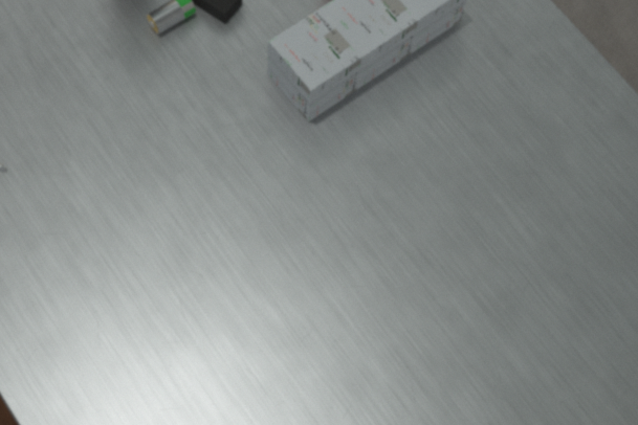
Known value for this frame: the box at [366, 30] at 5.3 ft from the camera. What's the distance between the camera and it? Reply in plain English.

The z-distance from the camera to the box at [366, 30] is 5.3 ft.

